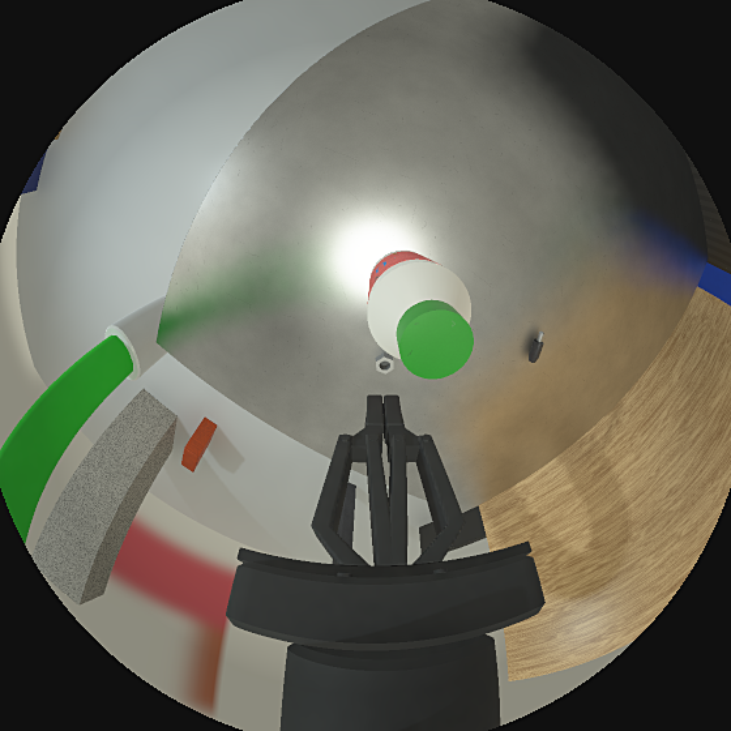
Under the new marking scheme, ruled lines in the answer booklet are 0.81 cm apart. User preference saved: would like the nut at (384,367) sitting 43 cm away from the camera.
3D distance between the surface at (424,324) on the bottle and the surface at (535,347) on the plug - 19.2 cm.
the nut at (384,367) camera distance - 22.6 cm.
